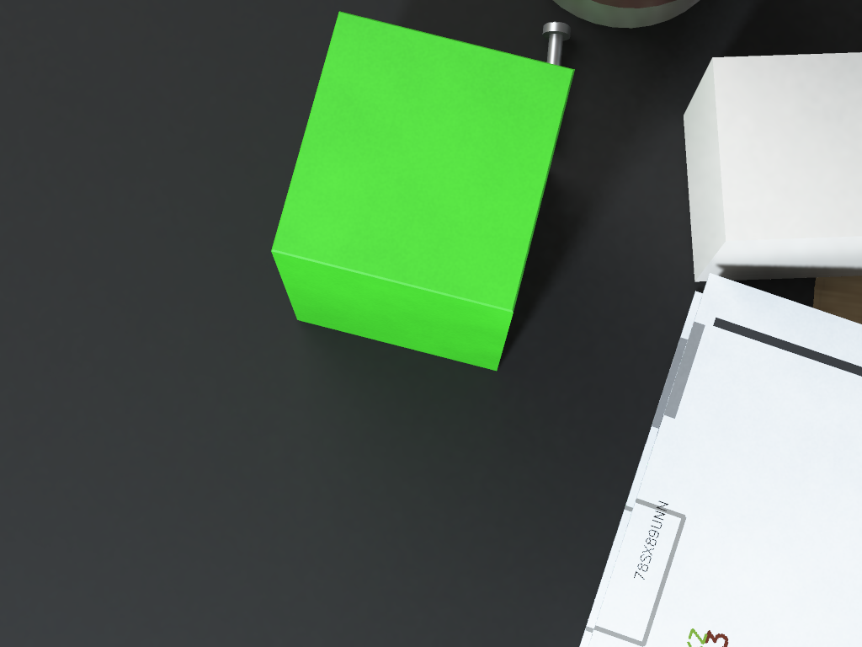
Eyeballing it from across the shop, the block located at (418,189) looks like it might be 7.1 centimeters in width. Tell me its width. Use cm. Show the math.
Depth ≈ 37.3 cm
Endpoints: (297, 159), (537, 220)
Apparent size = sqrt((537 - 297)^2 + (220 - 159)^2) = 248 px
Focal length ≈ 1680 px
Physical size = depth * apparent size / focal length = 37.3 * 248 / 1680 = 5.5 cm
